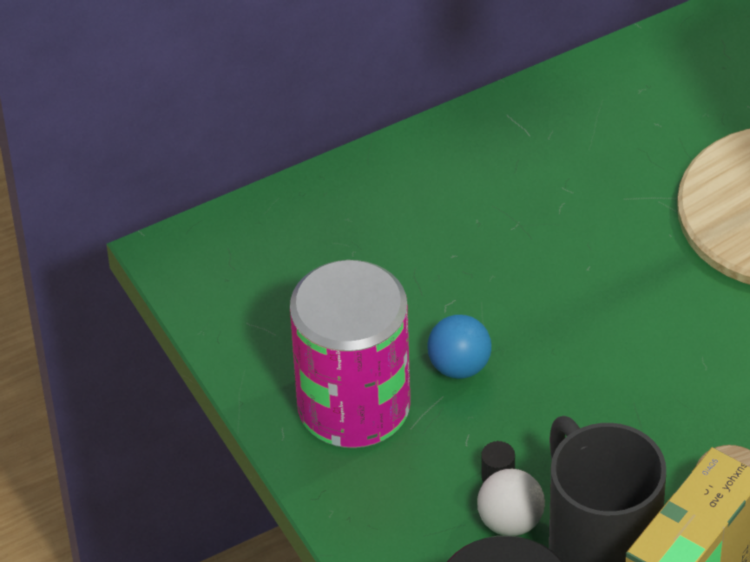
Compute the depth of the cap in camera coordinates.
2.1 m.

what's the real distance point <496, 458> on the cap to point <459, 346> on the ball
0.09 m.

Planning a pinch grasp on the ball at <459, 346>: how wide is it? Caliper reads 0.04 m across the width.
0.04 m.

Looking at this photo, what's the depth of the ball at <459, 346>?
2.06 m.

